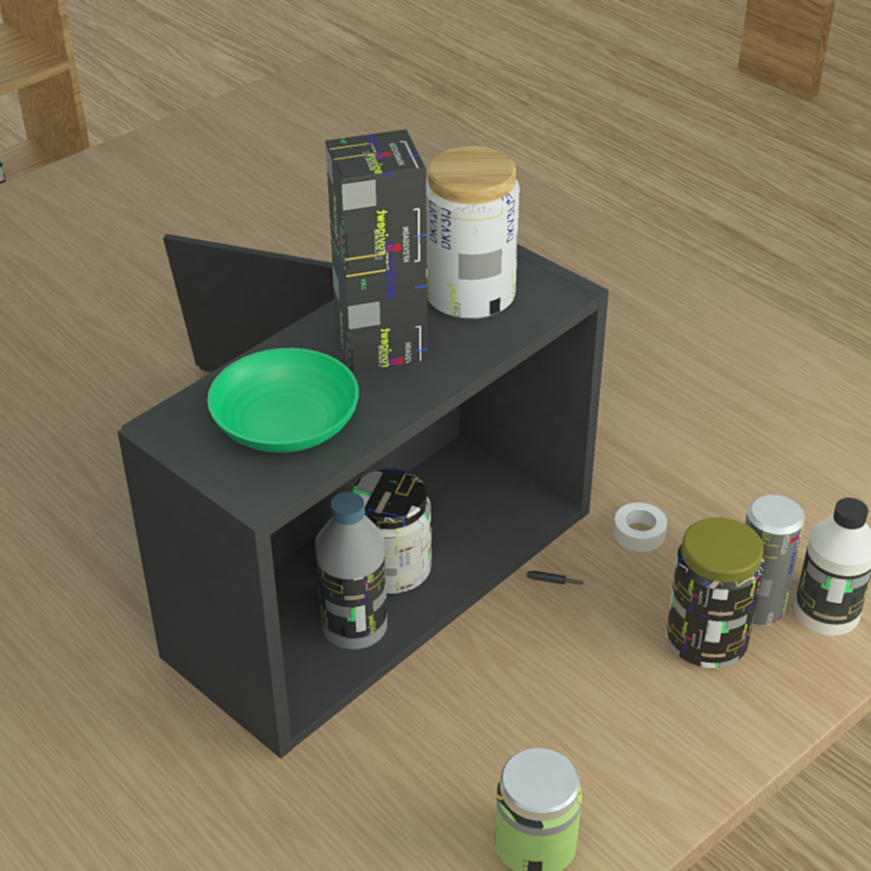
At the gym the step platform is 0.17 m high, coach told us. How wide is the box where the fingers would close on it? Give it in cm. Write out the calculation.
Distance ≈ 127.6 cm
Opposite edges: (332, 253), (426, 247)
Size in the image = sqrt((426 - 332)^2 + (253 - 247)^2) = 94 px
Focal length ≈ 1520 px
Actual size = distance * size in the image / focal length = 127.6 * 94 / 1520 = 7.9 cm
